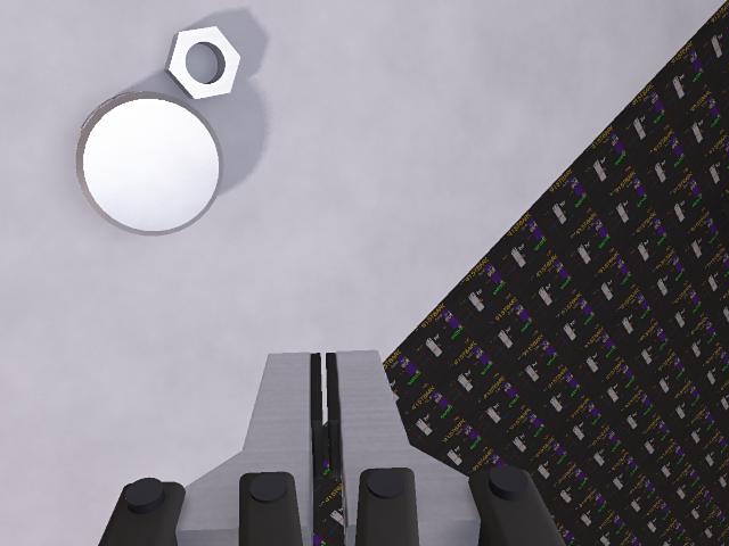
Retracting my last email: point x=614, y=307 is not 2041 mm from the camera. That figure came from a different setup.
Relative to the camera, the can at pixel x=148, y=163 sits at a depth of 345 mm.
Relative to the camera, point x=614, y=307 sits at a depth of 1719 mm.
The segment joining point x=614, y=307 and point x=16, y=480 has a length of 1618 mm.
